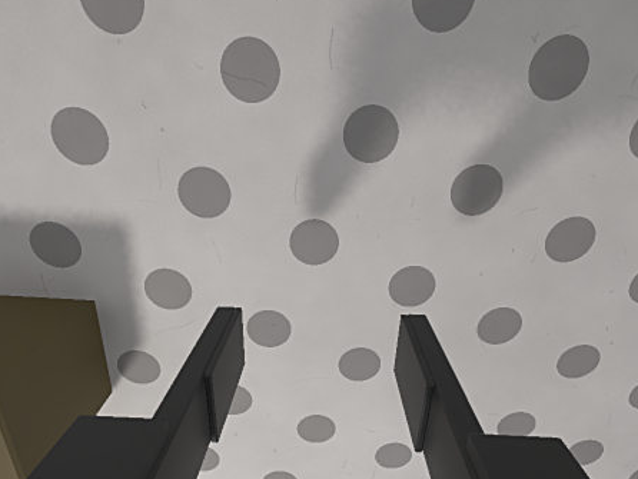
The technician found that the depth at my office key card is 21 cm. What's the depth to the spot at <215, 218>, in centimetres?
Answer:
14.4 cm
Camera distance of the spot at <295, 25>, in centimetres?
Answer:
11.9 cm
